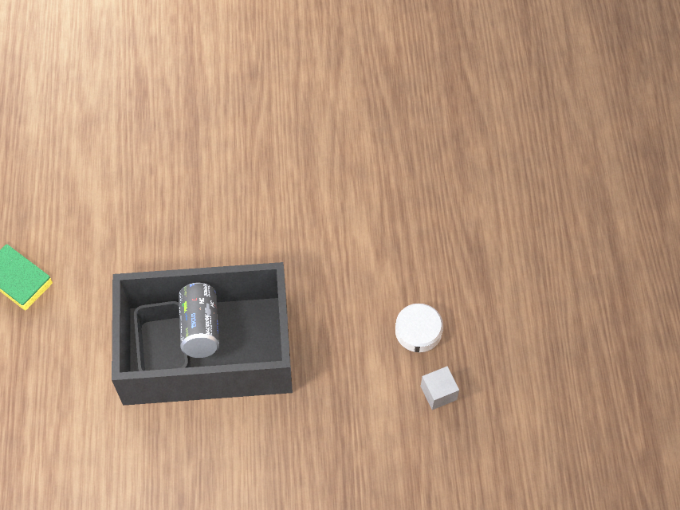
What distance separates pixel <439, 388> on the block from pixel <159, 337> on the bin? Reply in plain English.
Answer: The distance from pixel <439, 388> on the block to pixel <159, 337> on the bin is 0.51m.
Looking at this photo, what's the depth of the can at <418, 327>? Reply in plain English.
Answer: The can at <418, 327> has a depth from the camera of 2.12m.
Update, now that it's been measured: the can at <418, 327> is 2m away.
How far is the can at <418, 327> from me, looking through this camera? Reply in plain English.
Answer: Seen from the camera, the can at <418, 327> lies at a depth of 2m.
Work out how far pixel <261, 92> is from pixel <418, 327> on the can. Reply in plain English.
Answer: Going straight from pixel <418, 327> on the can to pixel <261, 92> covers 0.58m.
